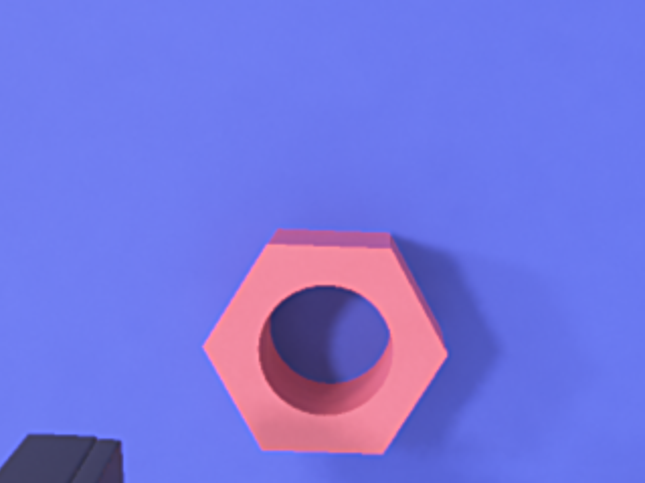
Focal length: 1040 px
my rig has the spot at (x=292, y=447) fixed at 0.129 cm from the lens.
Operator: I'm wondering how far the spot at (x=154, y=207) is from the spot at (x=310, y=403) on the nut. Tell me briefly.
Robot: Roughly 0.033 meters in a straight line.
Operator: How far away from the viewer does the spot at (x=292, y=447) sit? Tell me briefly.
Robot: I think there's been a mix-up: it looks like 0.129 meters, not 0.129 cm.
